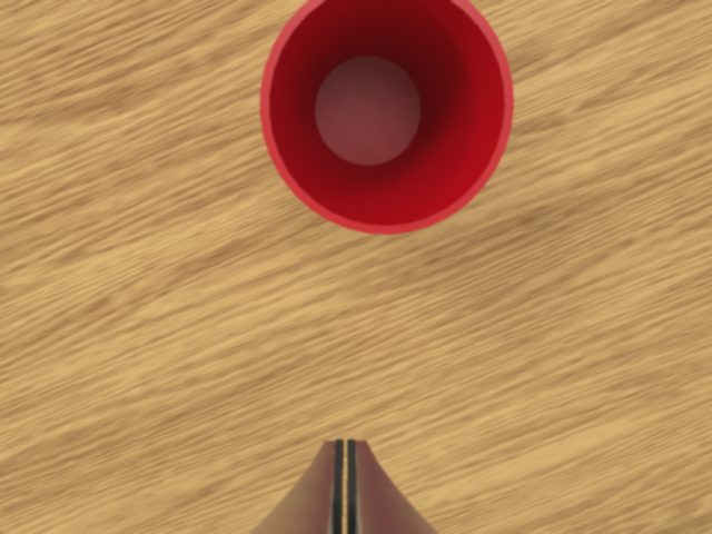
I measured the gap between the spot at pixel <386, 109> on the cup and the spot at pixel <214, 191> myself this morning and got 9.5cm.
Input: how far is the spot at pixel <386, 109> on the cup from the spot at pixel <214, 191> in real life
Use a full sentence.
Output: The 3D distance between the spot at pixel <386, 109> on the cup and the spot at pixel <214, 191> comes to 9.5cm.
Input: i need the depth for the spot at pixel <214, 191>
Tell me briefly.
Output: The spot at pixel <214, 191> sits 31.1cm from the camera.
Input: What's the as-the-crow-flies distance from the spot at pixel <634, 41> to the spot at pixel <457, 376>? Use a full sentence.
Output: As the crow flies, the spot at pixel <634, 41> to the spot at pixel <457, 376> is 19.2cm.
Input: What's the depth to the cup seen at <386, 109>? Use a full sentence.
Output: The z-distance from the camera to the cup seen at <386, 109> is 30.1cm.
